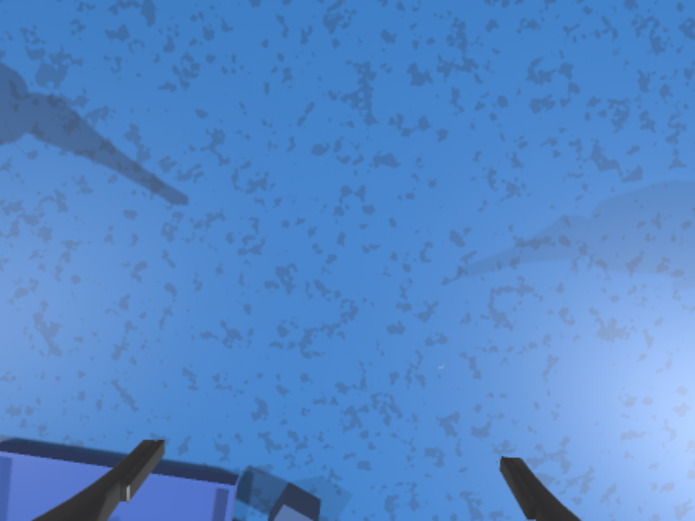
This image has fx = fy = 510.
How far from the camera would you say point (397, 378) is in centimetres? Approximately 28.2 centimetres.
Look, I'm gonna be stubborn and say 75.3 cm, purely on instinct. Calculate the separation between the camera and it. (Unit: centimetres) The camera is 28.2 centimetres from point (397, 378).
